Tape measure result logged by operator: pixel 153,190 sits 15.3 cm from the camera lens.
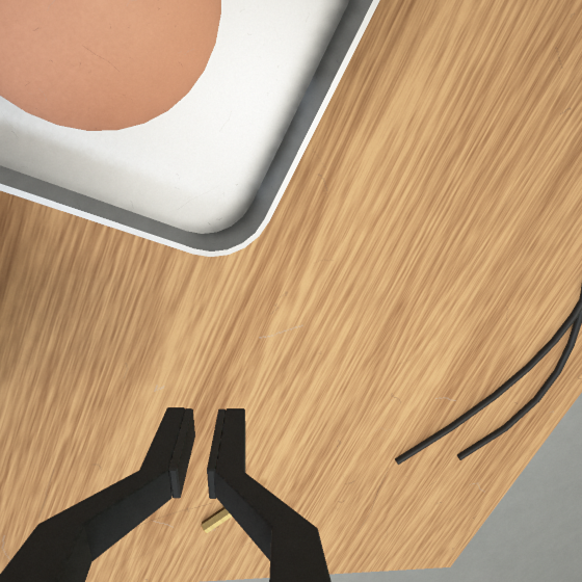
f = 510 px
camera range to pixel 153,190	15.3 cm
